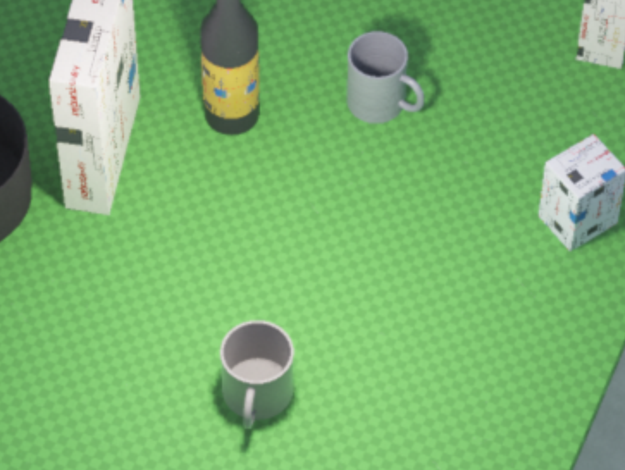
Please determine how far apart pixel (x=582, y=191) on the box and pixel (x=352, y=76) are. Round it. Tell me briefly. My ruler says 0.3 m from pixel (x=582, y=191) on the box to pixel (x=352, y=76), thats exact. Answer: Based on your figure, 0.3 m.
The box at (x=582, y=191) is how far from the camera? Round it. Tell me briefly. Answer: That's 2.8 m.
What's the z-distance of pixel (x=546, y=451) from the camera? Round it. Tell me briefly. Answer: The camera is 2.7 m from pixel (x=546, y=451).
